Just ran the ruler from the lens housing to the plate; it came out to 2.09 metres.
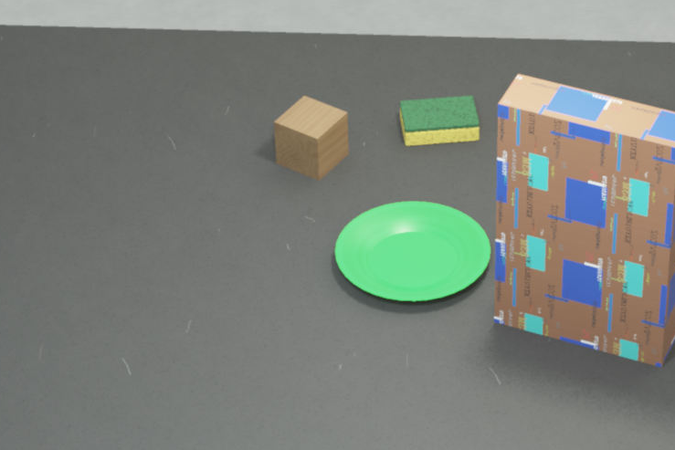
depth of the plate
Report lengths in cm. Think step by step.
Depth ≈ 209.0 cm (from the question)
No estimate is needed, so the answer is 209.0 cm.
